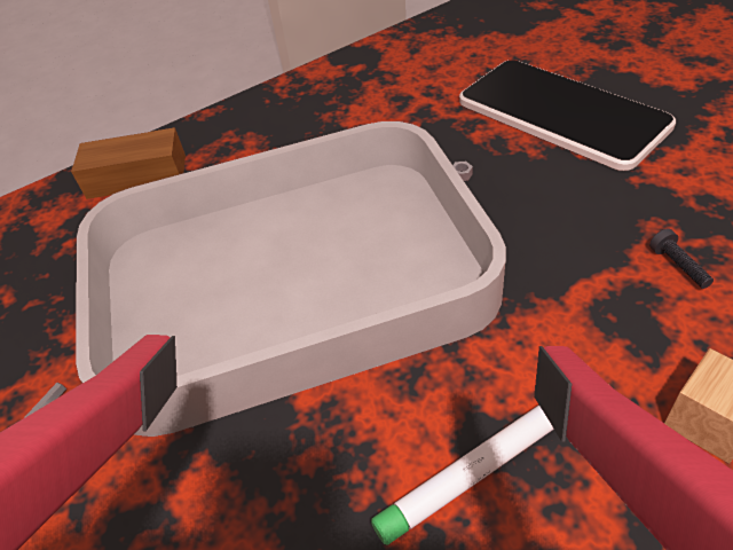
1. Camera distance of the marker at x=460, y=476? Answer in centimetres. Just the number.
27
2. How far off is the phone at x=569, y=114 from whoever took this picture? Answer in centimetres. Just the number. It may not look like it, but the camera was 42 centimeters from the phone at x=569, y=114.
42
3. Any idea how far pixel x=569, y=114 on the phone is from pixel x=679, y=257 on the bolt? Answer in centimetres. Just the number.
14
